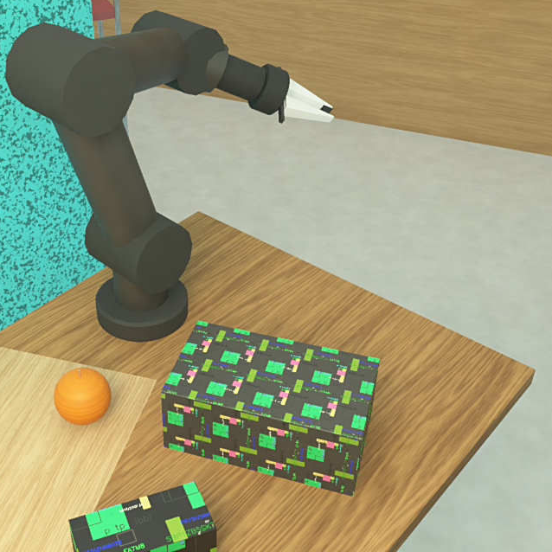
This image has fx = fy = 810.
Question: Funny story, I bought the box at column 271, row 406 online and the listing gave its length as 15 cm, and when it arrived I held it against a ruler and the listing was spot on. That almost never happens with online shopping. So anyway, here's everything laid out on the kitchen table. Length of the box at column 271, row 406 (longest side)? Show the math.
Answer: Actual span ≈ 15.0 cm (your figure)
Answer: 15.0 cm
